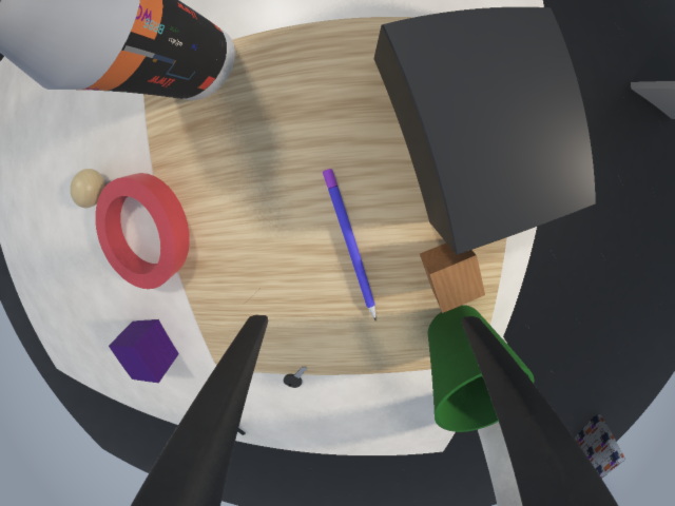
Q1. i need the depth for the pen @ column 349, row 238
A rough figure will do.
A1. Roughly 21 cm from the viewpoint.

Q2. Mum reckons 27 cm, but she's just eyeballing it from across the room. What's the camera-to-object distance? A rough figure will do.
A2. About 21 cm.

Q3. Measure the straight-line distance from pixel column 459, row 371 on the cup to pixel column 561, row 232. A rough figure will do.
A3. Somewhere around 113 cm.

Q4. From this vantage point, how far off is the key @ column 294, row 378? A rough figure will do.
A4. Depth: 28 cm.

